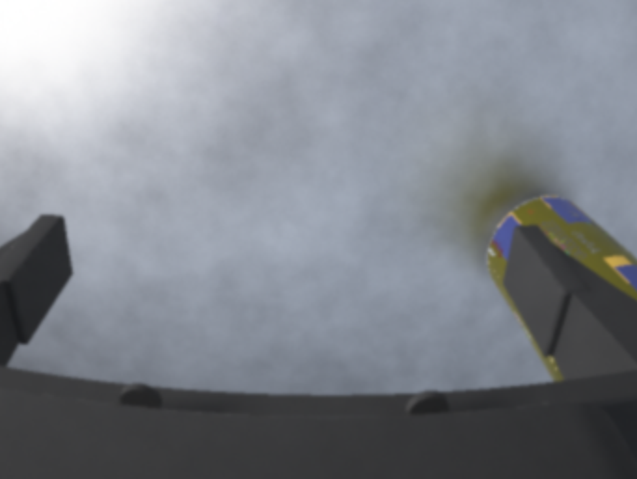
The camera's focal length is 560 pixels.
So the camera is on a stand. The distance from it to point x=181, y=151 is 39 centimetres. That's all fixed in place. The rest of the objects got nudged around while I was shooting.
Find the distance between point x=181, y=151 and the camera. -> It's 39 centimetres away.
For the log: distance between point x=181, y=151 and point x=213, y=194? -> 3.9 centimetres
